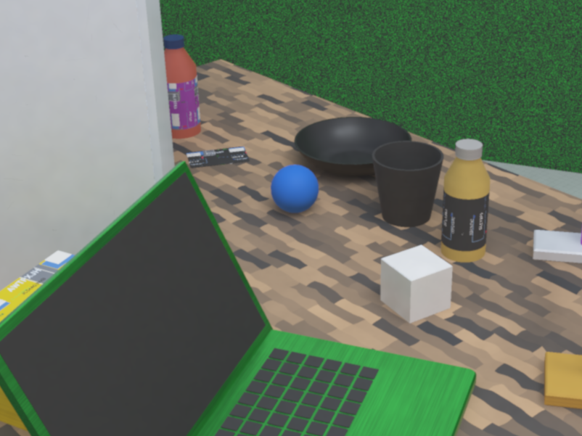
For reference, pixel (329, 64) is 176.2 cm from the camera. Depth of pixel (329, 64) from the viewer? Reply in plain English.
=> You said it's 176.2 cm.
